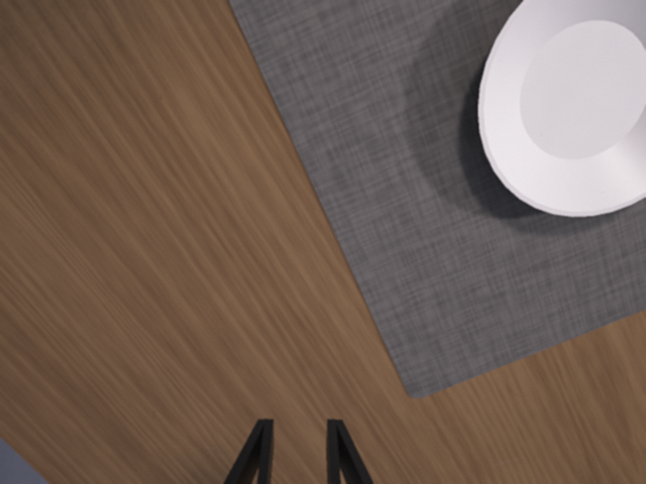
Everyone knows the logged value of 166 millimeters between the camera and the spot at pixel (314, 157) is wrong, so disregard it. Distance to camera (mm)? 295 millimeters.
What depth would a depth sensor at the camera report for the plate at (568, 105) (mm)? 290 millimeters.
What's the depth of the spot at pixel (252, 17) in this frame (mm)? 266 millimeters.
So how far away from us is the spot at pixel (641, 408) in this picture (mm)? 381 millimeters.
